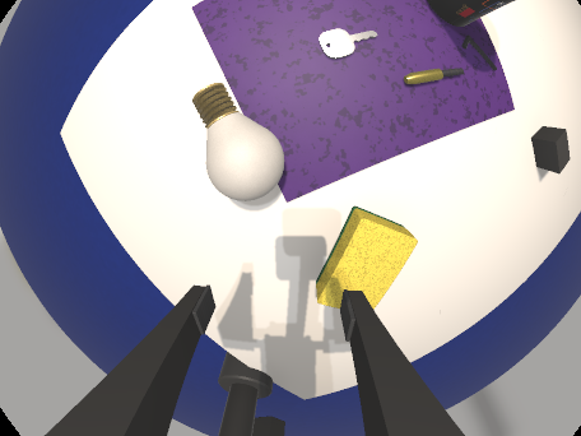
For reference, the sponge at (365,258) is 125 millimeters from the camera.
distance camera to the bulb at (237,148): 91 millimeters
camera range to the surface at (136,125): 126 millimeters
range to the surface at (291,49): 105 millimeters
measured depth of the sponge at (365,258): 125 millimeters
